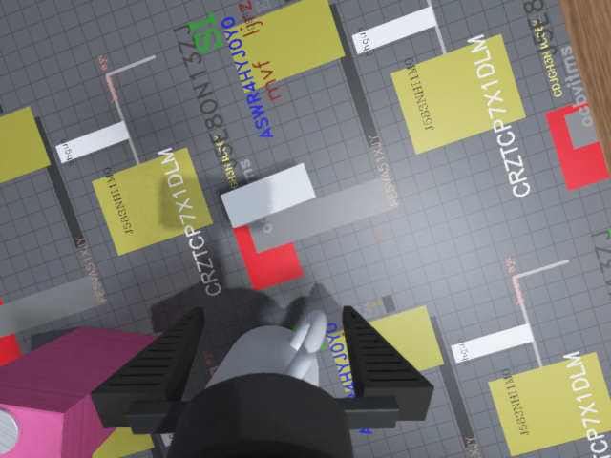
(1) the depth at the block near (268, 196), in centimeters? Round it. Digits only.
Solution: 21
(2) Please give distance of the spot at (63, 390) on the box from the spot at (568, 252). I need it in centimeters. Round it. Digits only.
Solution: 33
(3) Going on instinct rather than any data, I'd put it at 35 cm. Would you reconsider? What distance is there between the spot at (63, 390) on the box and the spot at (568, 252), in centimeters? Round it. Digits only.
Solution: 33
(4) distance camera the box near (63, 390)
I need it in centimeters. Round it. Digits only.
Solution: 17
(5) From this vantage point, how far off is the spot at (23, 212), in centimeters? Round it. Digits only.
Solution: 25
